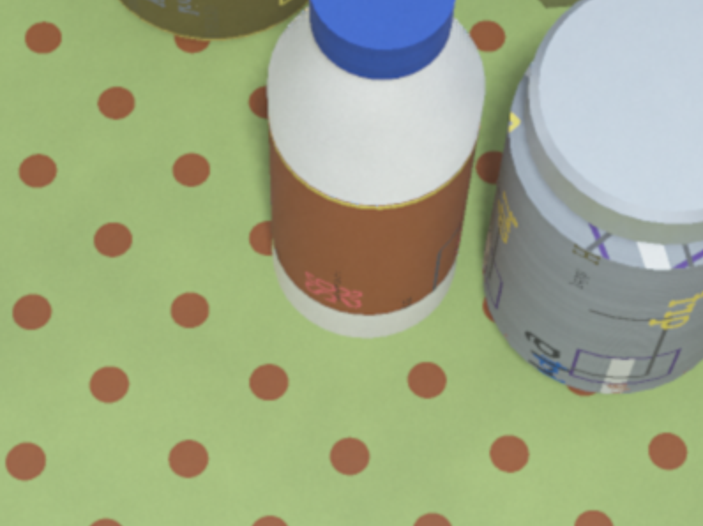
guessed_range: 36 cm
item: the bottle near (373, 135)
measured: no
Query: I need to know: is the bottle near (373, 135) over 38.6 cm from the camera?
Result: yes
